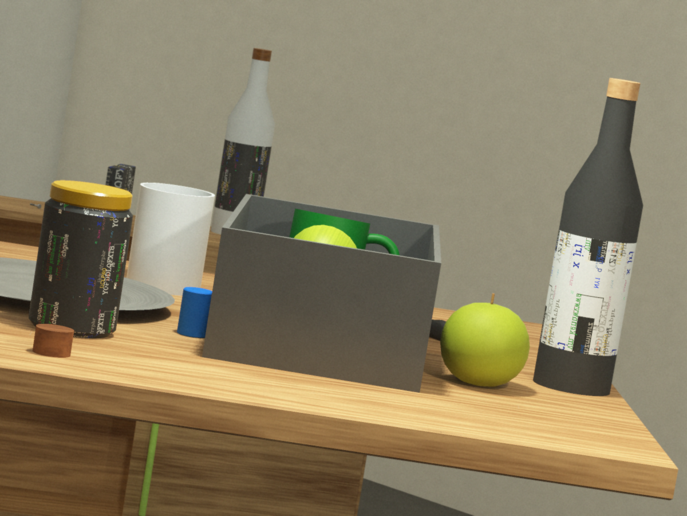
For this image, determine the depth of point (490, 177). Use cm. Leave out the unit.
537

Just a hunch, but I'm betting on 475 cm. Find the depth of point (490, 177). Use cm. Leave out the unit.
537

